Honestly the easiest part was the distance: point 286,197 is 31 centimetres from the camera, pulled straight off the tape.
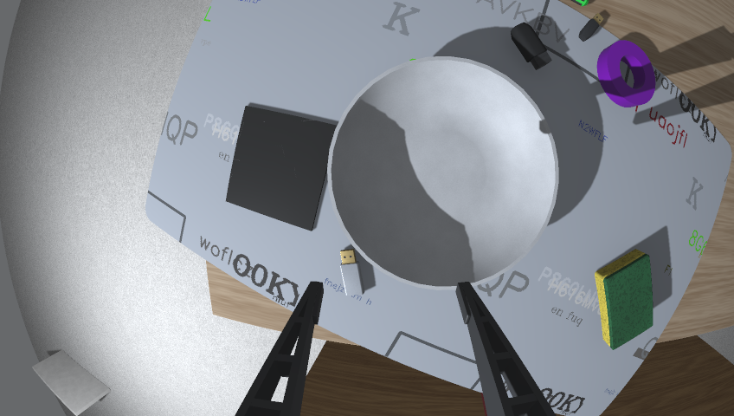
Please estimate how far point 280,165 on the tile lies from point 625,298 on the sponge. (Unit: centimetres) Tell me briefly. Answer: 39.5 centimeters
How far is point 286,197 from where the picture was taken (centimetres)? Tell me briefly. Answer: It's 31 centimeters away.
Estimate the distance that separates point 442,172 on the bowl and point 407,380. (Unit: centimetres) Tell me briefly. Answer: I get 71.9 centimeters.
